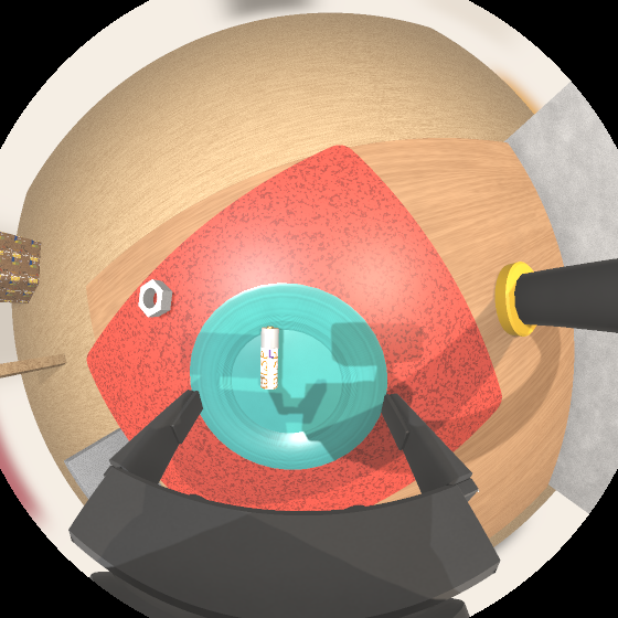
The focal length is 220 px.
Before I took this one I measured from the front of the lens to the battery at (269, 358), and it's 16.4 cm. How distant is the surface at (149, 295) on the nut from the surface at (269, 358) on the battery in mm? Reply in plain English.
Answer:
In the real scene, the surface at (269, 358) on the battery and the surface at (149, 295) on the nut are separated by 143 millimeters, point to point.
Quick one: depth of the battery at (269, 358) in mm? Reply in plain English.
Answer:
The camera depth at the battery at (269, 358) is 164 millimeters.
